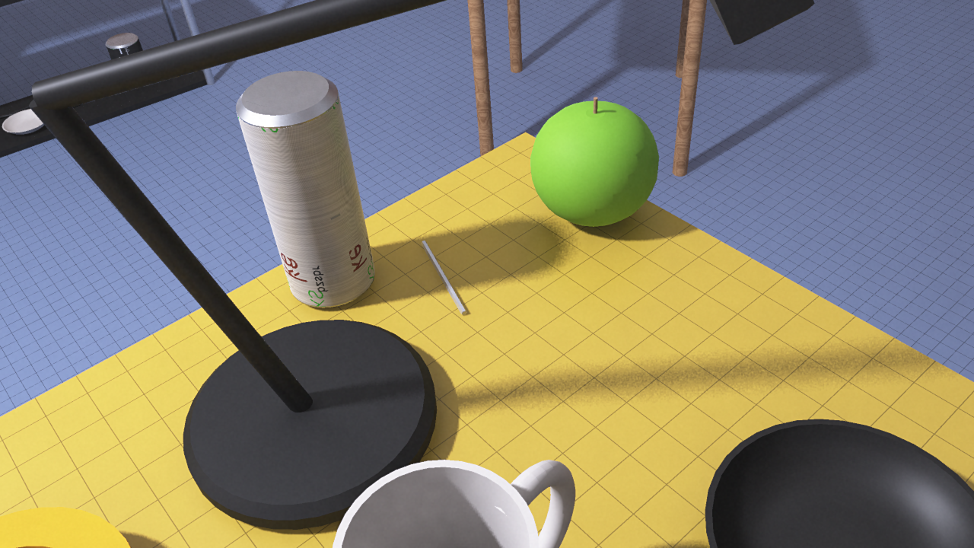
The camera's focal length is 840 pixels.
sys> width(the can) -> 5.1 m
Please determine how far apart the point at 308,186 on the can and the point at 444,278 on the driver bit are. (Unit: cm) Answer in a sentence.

The distance is about 11.1 cm.

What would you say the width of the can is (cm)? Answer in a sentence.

About 5.1 cm, going by the photo. Is 5.1 m a typo?

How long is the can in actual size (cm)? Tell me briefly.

Roughly 13.7 cm.

